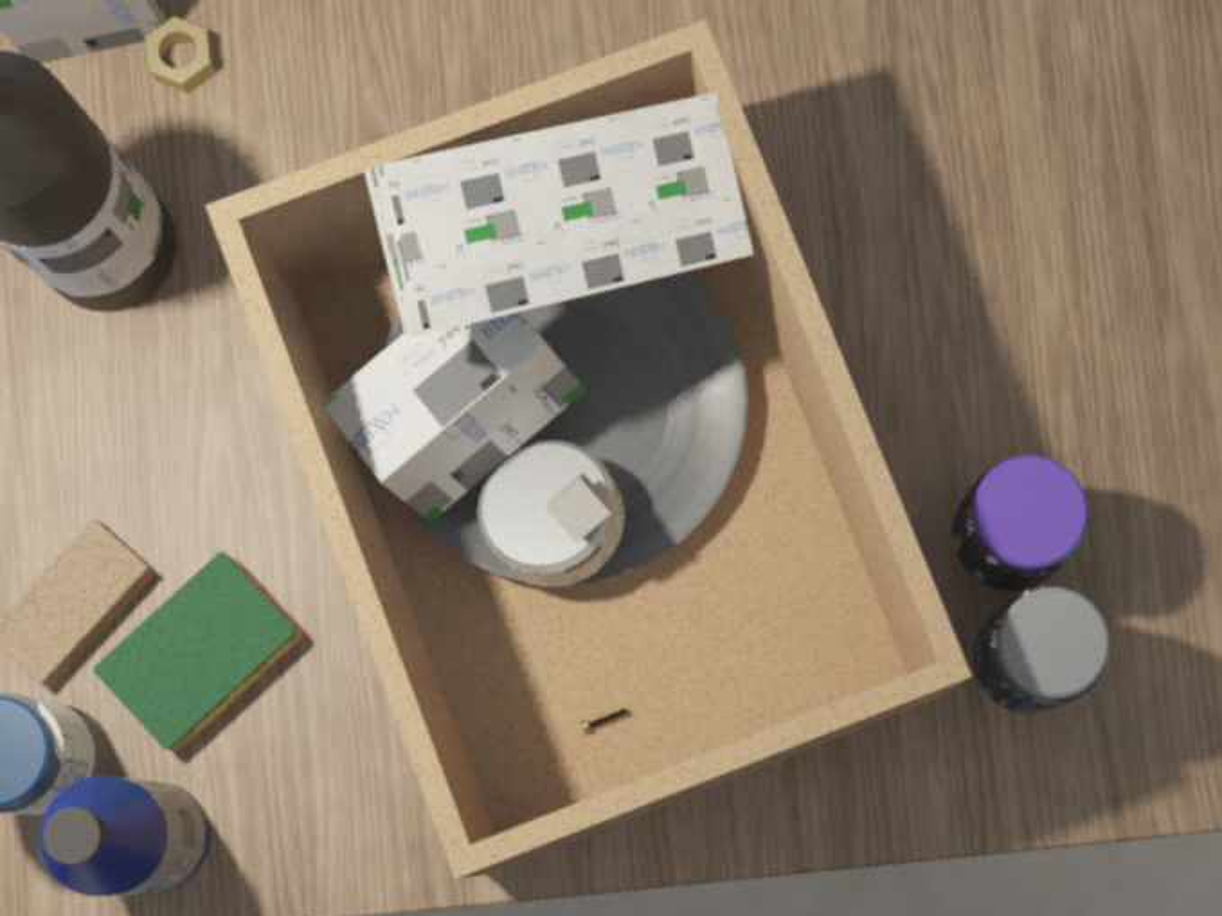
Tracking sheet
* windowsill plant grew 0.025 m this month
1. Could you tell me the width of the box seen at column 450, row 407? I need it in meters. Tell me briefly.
That'd be about 0.12 m.
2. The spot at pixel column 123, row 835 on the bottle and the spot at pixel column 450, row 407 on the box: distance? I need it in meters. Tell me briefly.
About 0.3 m apart.
